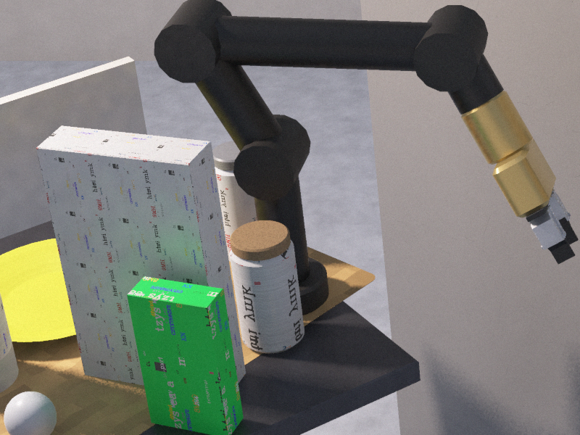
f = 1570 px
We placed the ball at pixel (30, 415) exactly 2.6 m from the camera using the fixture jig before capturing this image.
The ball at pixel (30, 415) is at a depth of 2.6 m.
